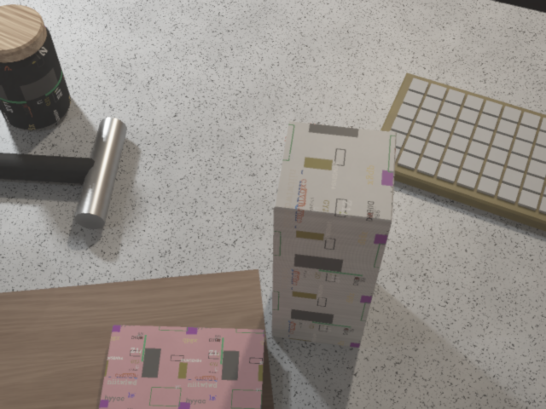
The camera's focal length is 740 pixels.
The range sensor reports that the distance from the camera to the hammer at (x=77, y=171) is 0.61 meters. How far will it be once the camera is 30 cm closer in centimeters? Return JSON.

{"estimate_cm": 31}

